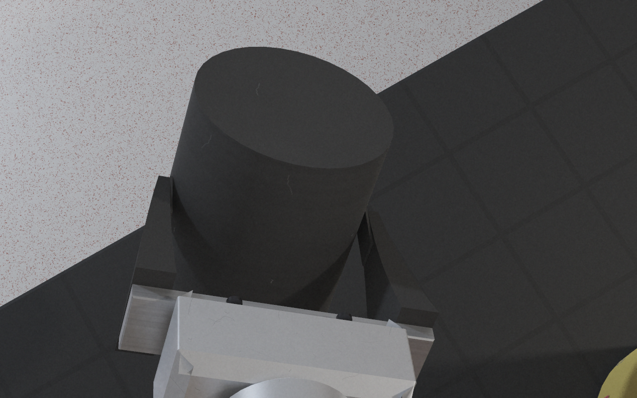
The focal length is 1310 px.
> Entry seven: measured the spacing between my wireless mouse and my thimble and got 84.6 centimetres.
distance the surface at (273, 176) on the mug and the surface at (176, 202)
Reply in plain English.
It's about 4.6 centimetres.
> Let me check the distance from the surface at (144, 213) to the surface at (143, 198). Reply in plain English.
Close to 1.6 centimetres.
